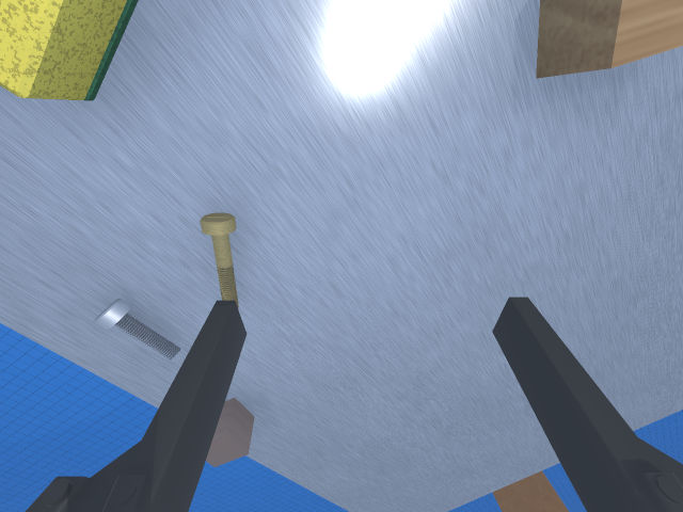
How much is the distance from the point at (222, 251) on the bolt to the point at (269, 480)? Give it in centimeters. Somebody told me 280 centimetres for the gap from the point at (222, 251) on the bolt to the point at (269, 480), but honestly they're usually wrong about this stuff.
205.2

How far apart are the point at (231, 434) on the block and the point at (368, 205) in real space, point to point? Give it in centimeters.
20.9

